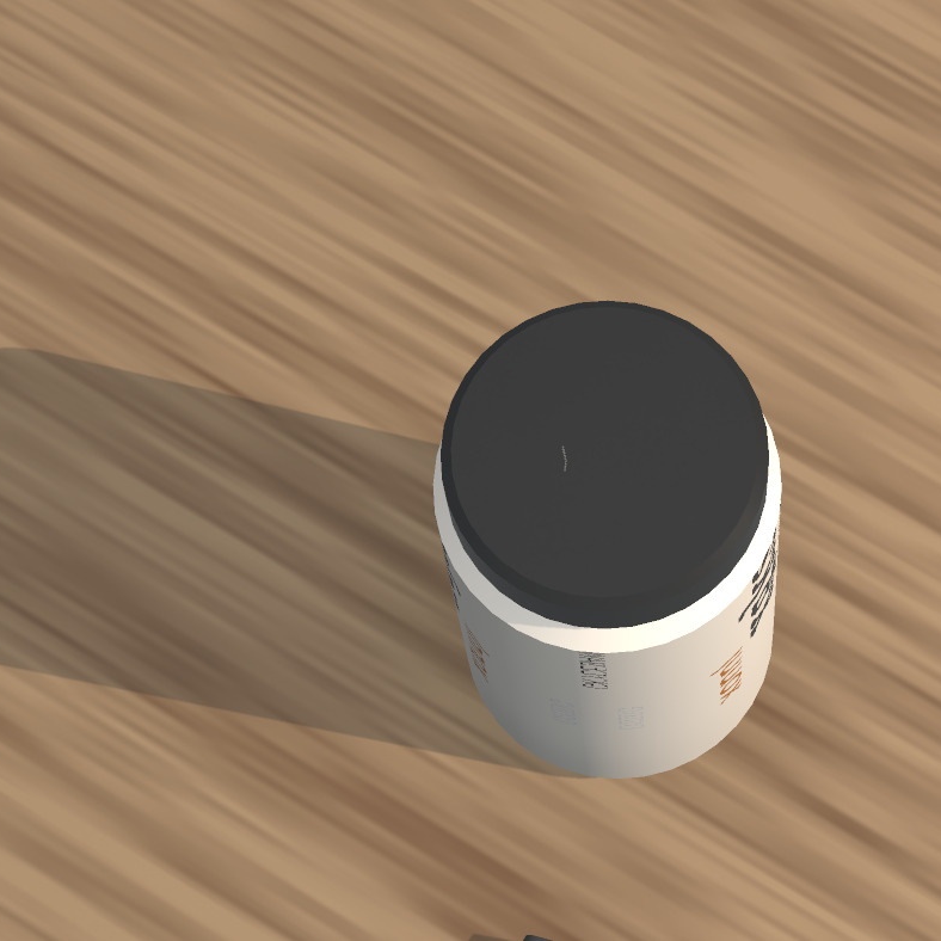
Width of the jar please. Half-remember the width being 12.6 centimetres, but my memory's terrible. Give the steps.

Depth ≈ 68.2 cm
Endpoints: (439, 529), (778, 549)
Apparent size = √((778 - 439)² + (549 - 529)²) = 340 px
Focal length ≈ 3730 px
True size = depth × apparent size / focal length = 68.2 × 340 / 3730 = 6.2 cm
